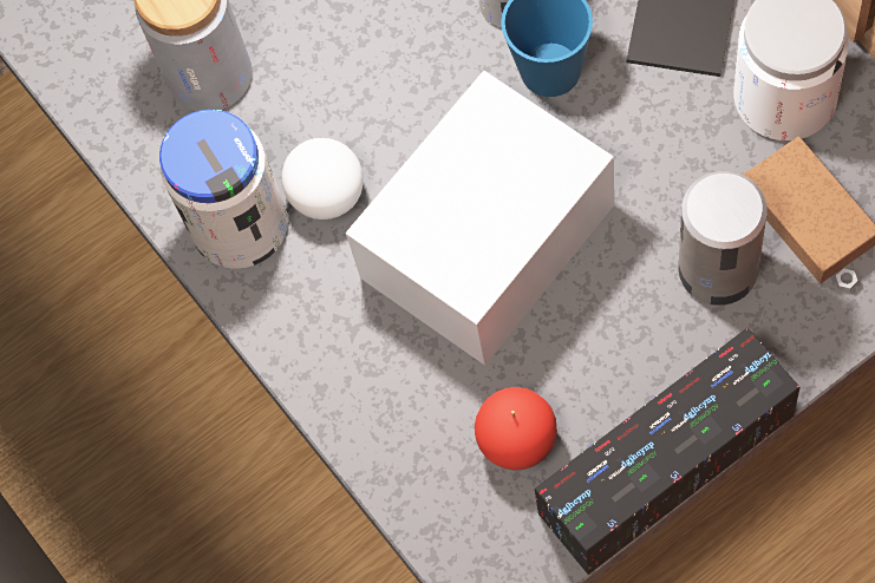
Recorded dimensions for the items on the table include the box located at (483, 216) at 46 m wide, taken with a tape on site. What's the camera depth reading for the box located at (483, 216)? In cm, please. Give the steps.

46 m can't be right, so I'll go by the picture.
Actual size ≈ 19.5 cm
Edge pixels: (406, 309), (559, 121)
Size in the image = sqrt((559 - 406)^2 + (309 - 121)^2) = 242 px
Focal length ≈ 2010 px
Depth = focal length * actual size / size in the image = 2010 * 19.5 / 242 = 162.0 cm
